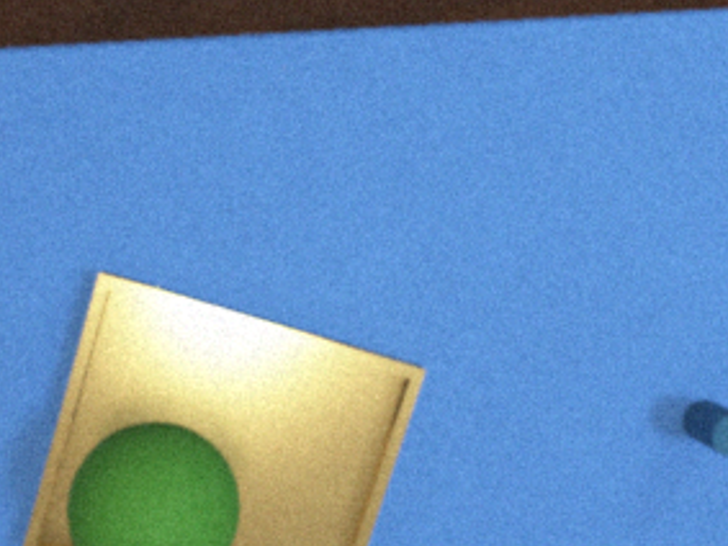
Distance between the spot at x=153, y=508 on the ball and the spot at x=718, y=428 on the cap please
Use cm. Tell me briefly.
approx 22.7 cm
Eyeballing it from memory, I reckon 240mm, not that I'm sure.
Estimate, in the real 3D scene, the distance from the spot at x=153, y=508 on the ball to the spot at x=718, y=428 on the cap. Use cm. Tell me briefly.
22.7 cm or so.
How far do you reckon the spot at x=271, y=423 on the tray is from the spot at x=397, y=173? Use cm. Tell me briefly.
11.6 cm or so.
